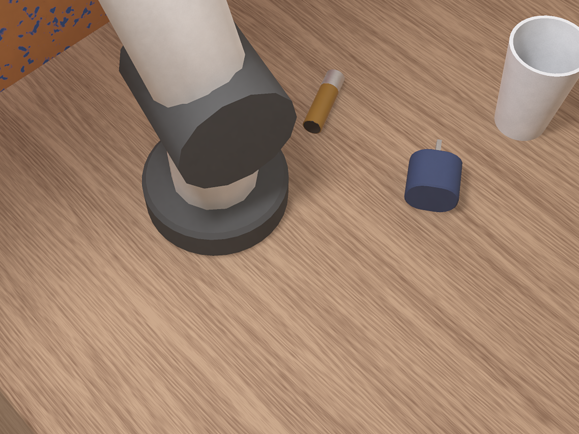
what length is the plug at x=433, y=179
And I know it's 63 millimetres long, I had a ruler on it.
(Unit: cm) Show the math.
Actual size ≈ 6.3 cm (as stated)
So the length is 6.3 cm.
